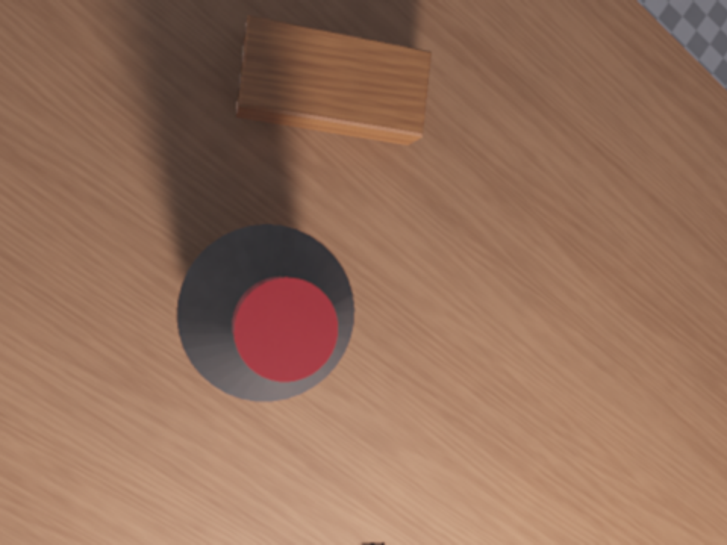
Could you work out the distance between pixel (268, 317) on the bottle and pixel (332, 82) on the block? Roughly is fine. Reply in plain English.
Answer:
~7 inches
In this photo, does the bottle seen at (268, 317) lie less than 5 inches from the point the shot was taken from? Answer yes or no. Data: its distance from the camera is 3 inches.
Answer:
yes
